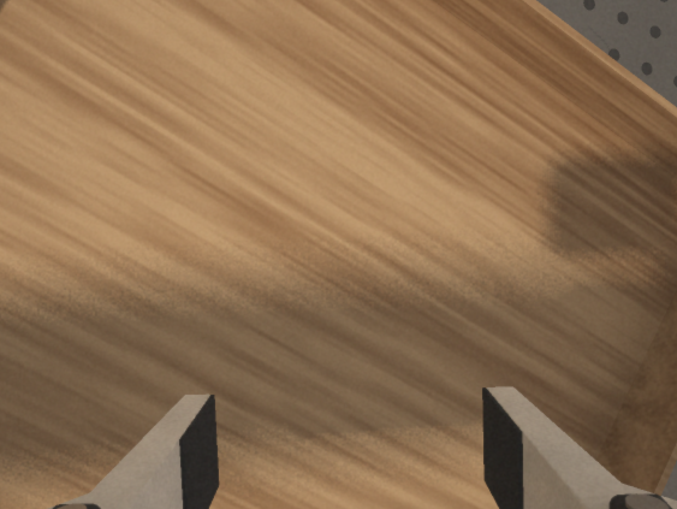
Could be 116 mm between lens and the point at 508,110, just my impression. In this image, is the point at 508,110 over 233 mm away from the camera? No
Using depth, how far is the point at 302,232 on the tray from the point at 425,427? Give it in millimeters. 73 mm
